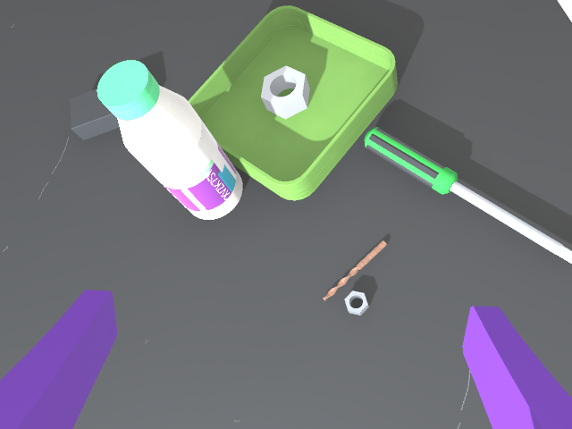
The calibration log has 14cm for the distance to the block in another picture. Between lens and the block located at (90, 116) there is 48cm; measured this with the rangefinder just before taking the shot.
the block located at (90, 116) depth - 48cm
